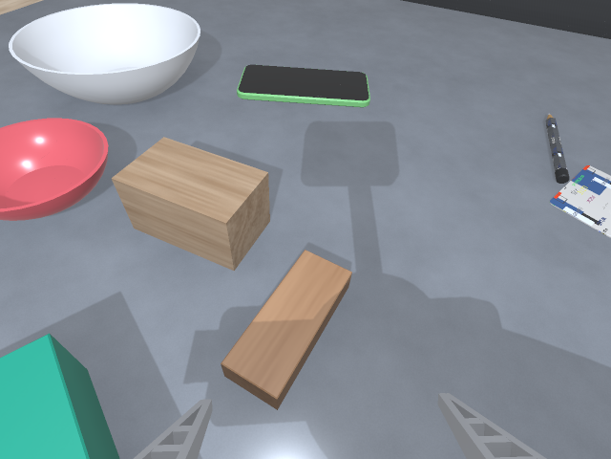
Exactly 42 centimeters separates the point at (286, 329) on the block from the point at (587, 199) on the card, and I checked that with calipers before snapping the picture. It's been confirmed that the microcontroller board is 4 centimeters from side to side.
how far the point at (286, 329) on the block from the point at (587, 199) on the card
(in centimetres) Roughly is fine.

42 centimeters, as you mentioned.

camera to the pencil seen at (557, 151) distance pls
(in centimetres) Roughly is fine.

That's 50 centimeters.

